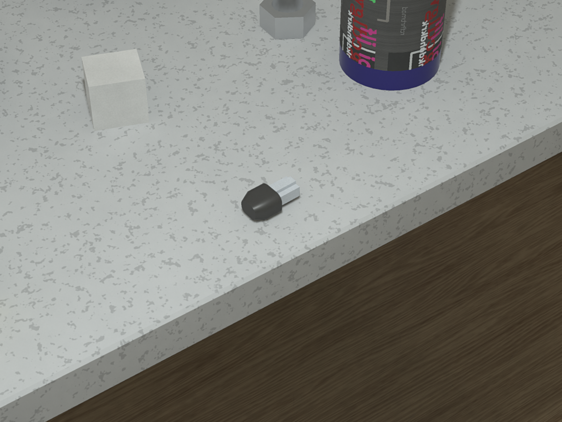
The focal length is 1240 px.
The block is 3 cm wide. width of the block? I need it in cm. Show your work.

True size ≈ 3.0 cm (given)
No estimate is needed, so the answer is 3.0 cm.
